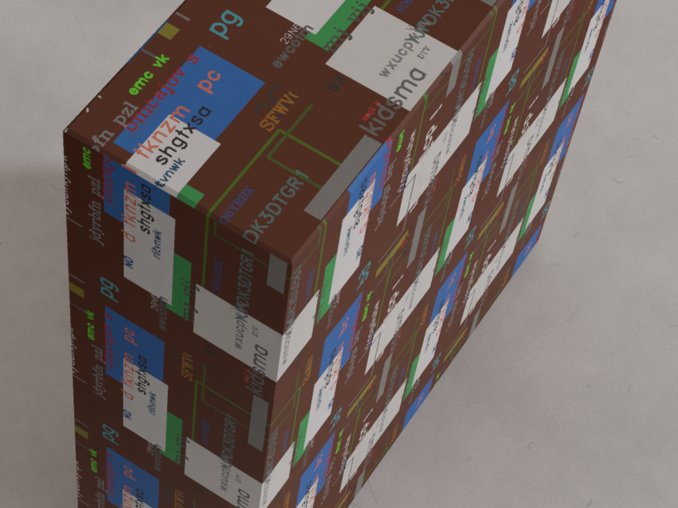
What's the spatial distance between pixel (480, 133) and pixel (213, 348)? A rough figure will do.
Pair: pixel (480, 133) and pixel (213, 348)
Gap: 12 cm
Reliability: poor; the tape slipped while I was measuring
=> 9 cm
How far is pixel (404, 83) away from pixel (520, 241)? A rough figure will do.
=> 20 cm
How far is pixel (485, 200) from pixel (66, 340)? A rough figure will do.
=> 15 cm
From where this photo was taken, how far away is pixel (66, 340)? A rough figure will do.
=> 58 cm
